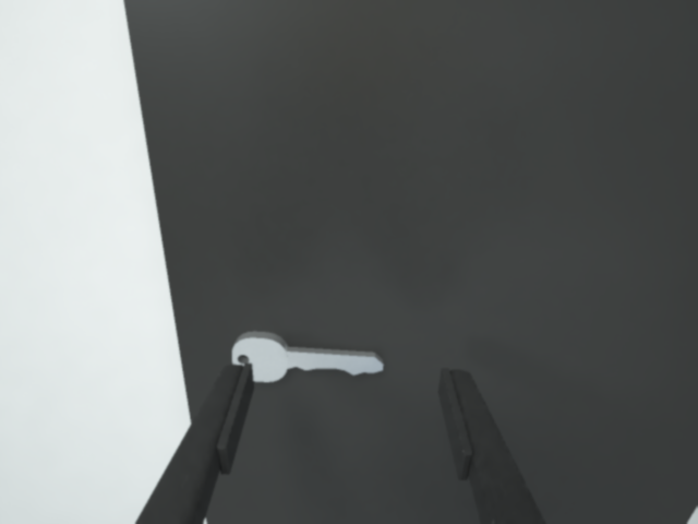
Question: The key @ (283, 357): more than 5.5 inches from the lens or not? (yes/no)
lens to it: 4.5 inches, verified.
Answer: no

